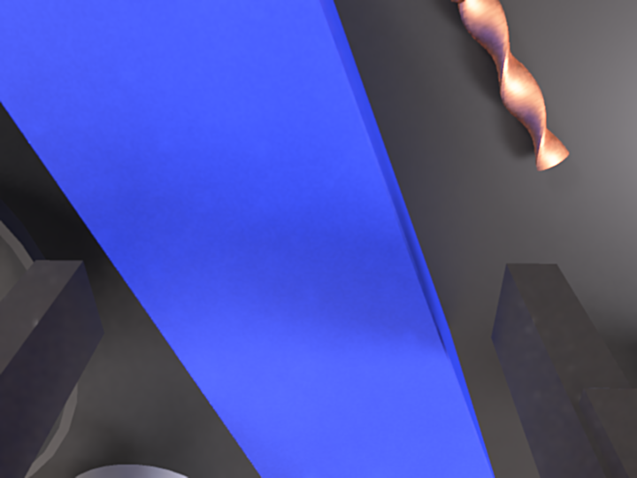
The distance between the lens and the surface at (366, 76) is 156 millimetres.
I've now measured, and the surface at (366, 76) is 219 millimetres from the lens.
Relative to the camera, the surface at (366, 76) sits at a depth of 219 millimetres.
